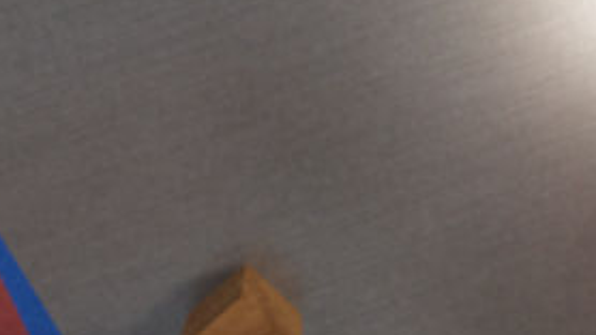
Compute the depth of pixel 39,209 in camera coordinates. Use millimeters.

About 222 millimeters.

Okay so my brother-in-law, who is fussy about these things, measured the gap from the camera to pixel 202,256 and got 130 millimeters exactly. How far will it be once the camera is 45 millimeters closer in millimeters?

85 millimeters.

